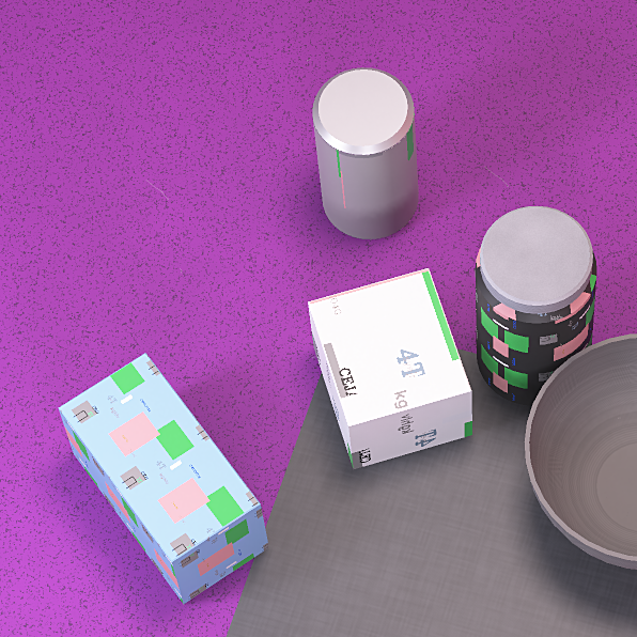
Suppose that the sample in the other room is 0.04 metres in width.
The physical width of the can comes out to 0.06 metres.
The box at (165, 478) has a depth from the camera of 1.73 metres.
